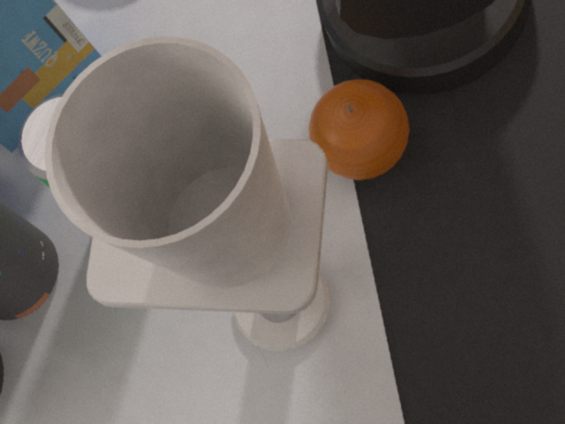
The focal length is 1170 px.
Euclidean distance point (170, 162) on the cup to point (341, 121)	16.9 cm.
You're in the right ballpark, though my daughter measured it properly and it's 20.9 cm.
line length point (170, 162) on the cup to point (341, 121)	20.9 cm.
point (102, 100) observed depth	62.4 cm.
